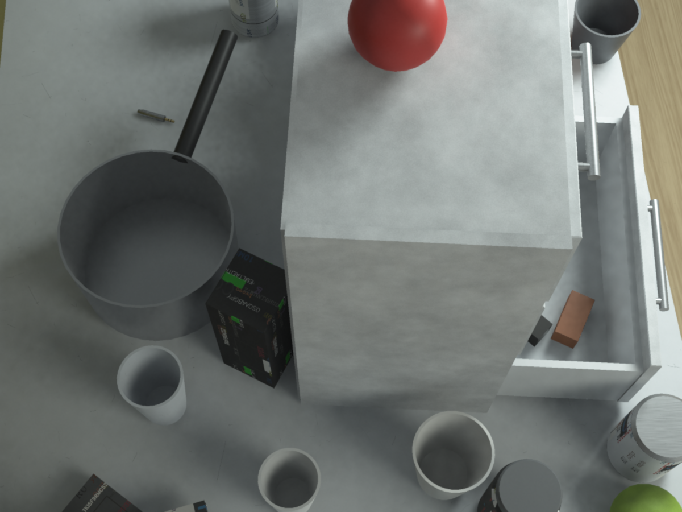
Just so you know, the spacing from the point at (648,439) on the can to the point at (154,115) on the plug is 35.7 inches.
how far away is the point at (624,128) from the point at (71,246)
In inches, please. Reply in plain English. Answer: The point at (71,246) and the point at (624,128) are 32.4 inches apart.
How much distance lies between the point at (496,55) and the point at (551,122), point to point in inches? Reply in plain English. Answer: Taking depth into account, the point at (496,55) and the point at (551,122) are 3.7 inches apart.
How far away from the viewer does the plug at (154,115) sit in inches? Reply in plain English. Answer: Relative to the camera, the plug at (154,115) sits at a depth of 64 inches.
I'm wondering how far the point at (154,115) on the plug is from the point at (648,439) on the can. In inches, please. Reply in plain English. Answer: As the crow flies, the point at (648,439) on the can to the point at (154,115) on the plug is 35.7 inches.
